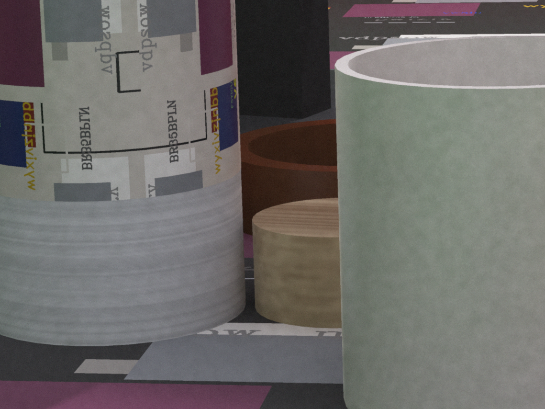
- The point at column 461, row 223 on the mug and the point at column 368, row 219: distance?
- 2.6 centimetres
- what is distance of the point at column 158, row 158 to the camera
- 56.1 centimetres
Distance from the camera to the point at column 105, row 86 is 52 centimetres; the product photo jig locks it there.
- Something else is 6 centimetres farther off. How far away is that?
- 58 centimetres
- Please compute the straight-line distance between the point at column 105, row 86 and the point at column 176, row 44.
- 2.1 centimetres
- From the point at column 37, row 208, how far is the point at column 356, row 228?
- 10.4 centimetres
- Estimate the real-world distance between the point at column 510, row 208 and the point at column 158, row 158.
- 12 centimetres
